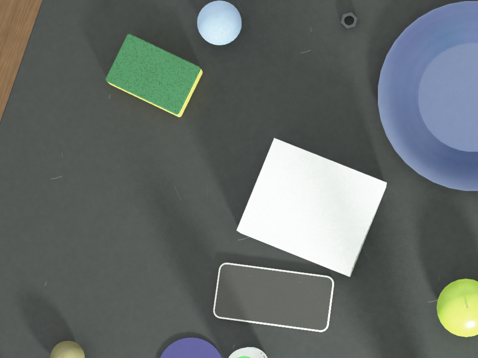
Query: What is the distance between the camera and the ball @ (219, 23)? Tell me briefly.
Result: 6.3 feet, roughly.
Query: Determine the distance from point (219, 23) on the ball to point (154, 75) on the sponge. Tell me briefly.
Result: Just about 0.4 feet.
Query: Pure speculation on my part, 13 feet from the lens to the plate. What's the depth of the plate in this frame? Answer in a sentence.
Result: The camera is 6.4 feet from the plate.
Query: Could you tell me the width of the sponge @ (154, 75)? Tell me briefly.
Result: 0.2 feet, roughly.
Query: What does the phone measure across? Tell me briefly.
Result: Probably around 0.2 feet.
